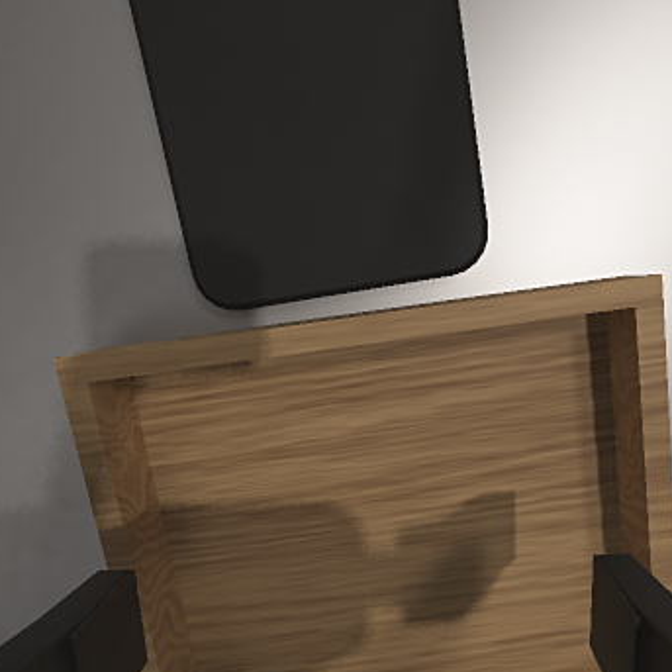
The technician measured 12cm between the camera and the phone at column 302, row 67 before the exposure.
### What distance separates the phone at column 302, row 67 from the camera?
12cm

